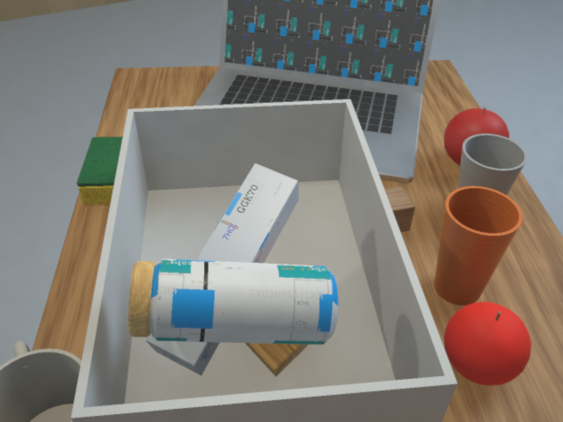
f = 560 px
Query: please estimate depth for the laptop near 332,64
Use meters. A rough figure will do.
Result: 0.91 metres
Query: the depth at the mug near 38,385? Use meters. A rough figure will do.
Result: 0.47 metres
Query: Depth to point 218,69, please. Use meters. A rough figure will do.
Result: 0.95 metres
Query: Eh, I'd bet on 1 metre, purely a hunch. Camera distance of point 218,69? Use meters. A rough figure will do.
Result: 0.95 metres
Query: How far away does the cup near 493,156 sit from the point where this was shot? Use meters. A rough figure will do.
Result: 0.7 metres
